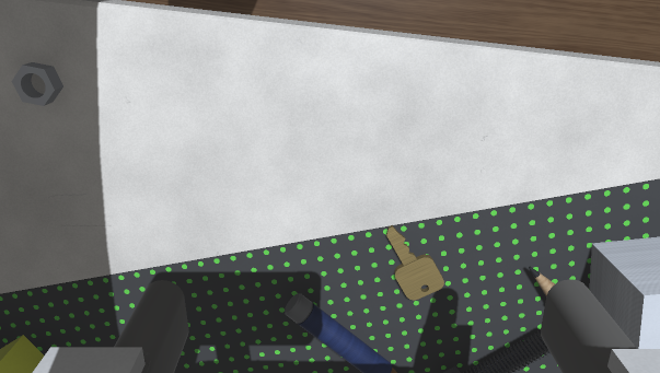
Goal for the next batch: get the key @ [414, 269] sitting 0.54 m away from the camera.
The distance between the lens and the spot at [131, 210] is 0.25 m.
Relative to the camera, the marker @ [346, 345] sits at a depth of 0.26 m.
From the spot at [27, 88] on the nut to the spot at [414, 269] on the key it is 0.19 m.
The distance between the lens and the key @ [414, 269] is 0.26 m.
